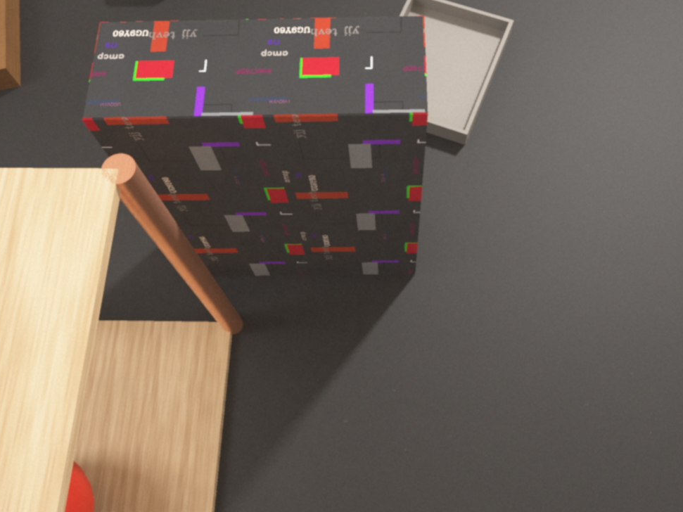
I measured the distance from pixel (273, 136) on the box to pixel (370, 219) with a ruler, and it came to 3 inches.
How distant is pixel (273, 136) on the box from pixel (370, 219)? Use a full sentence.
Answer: Between pixel (273, 136) on the box and pixel (370, 219), the distance is 3 inches.
